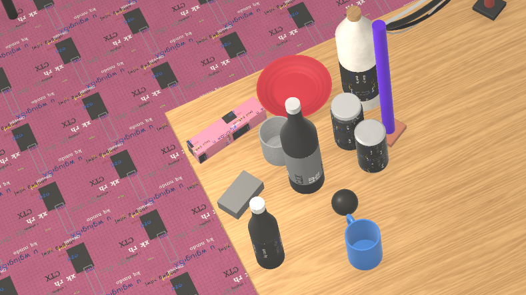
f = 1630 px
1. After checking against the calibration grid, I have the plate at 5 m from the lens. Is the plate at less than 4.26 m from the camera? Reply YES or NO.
NO
